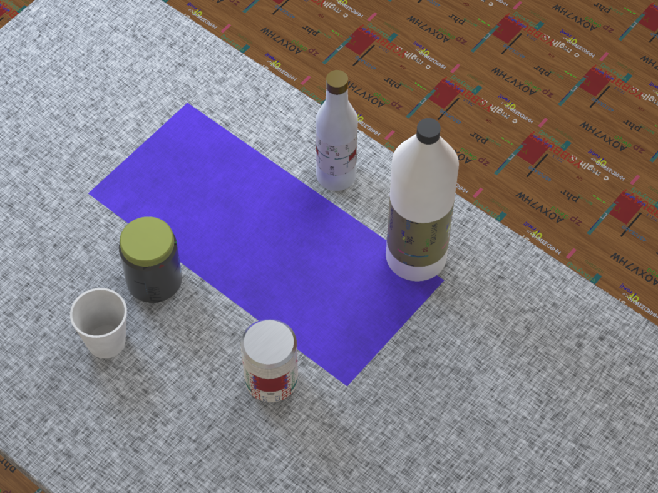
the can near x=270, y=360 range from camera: 1.9 m.
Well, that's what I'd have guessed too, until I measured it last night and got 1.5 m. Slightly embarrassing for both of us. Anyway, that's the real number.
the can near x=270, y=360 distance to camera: 1.5 m.
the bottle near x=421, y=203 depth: 1.5 m.
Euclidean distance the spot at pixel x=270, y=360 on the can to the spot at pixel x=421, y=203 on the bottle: 0.2 m.
